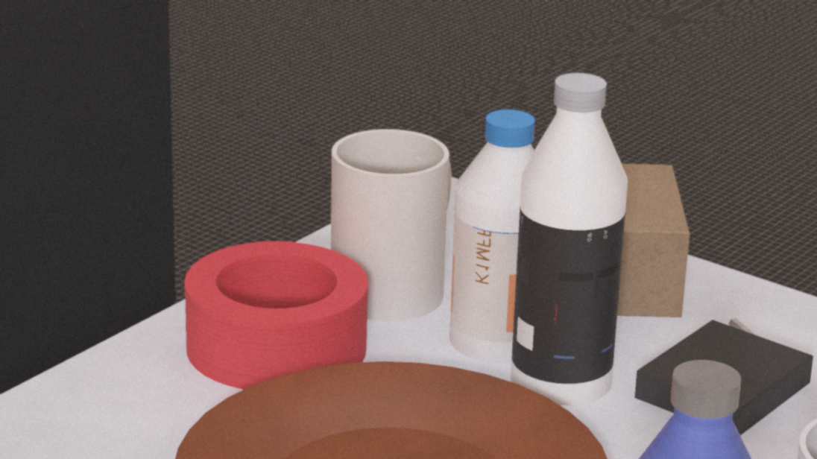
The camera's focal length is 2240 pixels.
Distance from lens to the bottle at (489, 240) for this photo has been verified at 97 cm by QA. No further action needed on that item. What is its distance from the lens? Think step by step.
Distance from the camera ≈ 97.0 cm (given)
No estimate is needed, so the answer is 97.0 cm.
